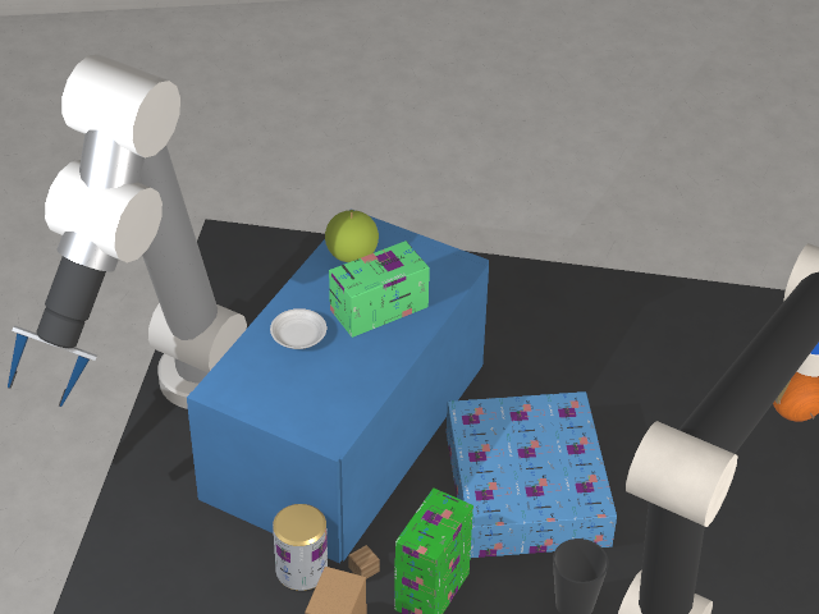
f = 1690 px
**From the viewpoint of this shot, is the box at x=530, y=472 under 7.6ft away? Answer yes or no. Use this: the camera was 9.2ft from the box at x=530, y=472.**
No.

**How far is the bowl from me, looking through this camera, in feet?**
9.1

